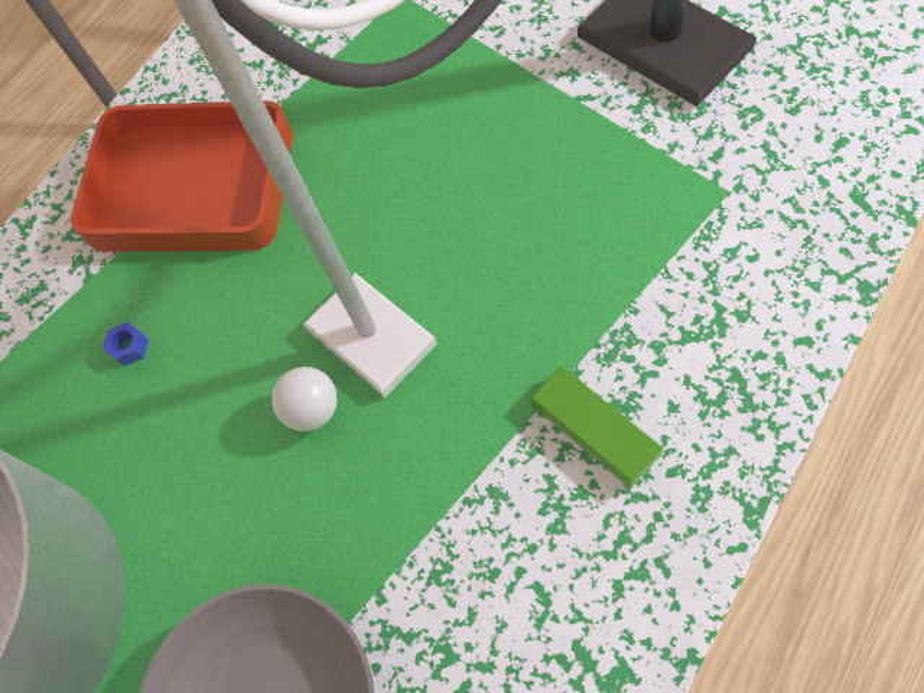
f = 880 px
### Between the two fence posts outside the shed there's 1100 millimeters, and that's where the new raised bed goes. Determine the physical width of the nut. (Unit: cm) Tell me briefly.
About 3.3 cm across.

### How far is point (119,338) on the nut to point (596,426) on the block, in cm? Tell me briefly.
Roughly 35.1 cm in a straight line.

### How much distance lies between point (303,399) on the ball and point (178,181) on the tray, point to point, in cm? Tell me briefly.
24.5 cm

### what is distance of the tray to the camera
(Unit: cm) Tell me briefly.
Approximately 69.6 cm.

